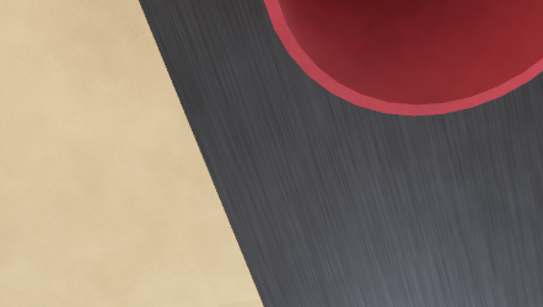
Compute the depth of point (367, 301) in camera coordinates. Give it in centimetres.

34.7 cm

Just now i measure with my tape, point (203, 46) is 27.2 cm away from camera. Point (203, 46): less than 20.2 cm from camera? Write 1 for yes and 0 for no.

0

